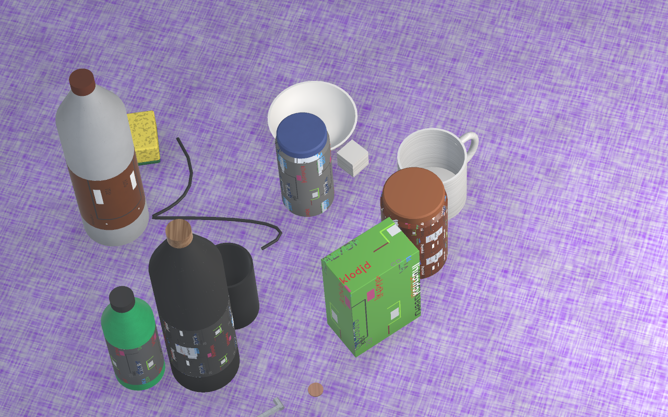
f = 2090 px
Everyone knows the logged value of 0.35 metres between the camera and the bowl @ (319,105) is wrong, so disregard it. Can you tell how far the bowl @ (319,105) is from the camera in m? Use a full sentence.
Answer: The range from the camera to the bowl @ (319,105) is 2.86 metres.
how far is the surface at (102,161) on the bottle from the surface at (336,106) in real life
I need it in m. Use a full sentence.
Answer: The surface at (102,161) on the bottle and the surface at (336,106) are 0.4 metres apart.
